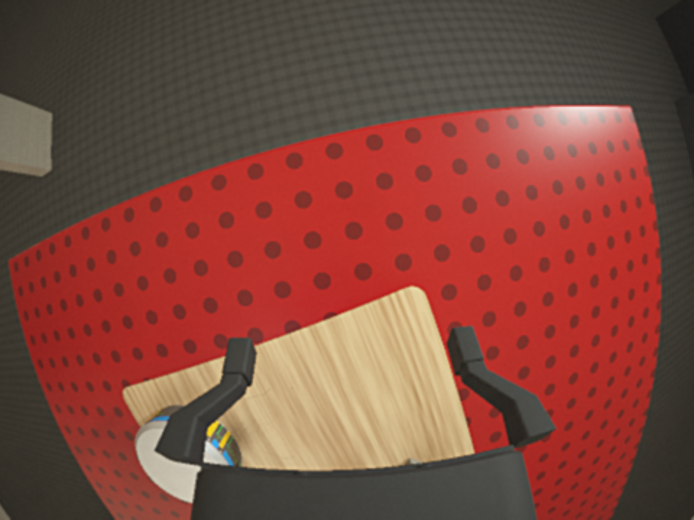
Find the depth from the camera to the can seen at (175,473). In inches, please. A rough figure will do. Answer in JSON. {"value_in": 7}
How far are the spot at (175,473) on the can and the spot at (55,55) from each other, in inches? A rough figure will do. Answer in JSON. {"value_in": 73}
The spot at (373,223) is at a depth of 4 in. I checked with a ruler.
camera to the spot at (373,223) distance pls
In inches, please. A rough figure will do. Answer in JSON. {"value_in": 4}
